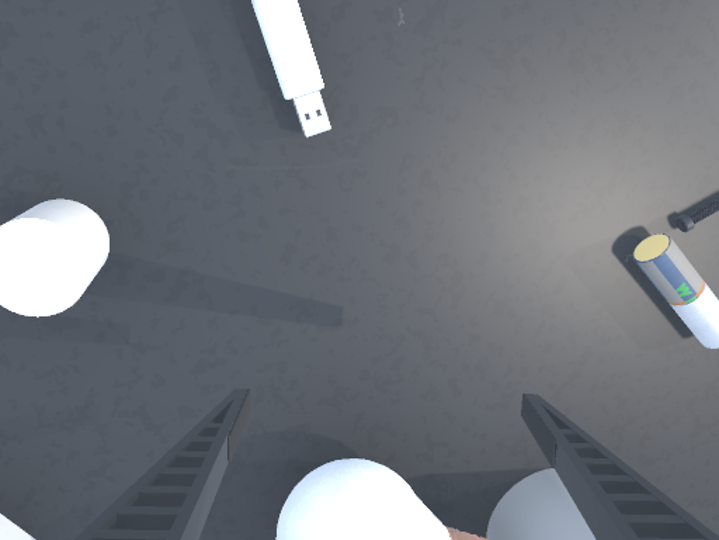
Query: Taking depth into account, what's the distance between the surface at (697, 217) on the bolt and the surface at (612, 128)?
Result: 1.9 in.
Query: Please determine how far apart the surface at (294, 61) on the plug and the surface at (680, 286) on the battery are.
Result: 6.1 in.
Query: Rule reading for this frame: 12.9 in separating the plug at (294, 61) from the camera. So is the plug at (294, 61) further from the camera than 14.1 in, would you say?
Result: No.
